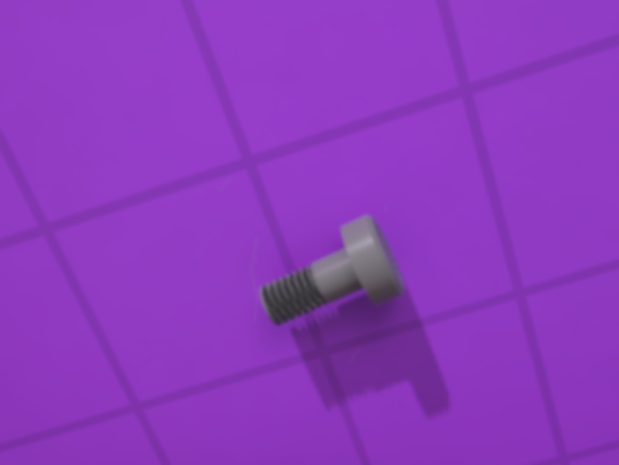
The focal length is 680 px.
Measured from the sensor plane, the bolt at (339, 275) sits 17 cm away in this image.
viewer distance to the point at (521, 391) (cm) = 19.6
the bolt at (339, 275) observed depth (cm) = 17
